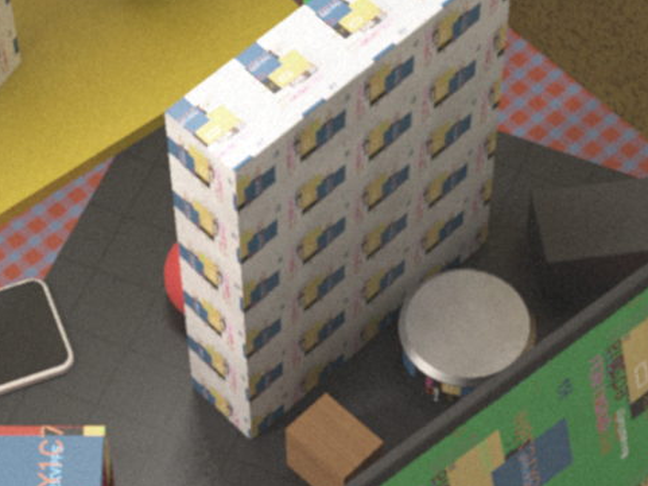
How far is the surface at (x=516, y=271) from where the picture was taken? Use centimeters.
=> 156 cm
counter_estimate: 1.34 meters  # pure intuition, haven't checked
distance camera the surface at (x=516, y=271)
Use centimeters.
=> 156 cm
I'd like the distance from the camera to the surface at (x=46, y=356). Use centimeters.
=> 152 cm
